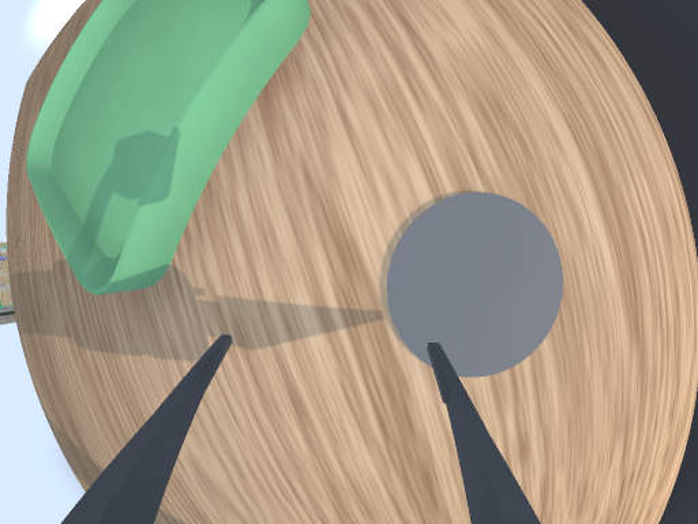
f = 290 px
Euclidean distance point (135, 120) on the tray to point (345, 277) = 9 in
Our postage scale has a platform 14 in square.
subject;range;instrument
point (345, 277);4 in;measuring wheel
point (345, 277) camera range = 4 in
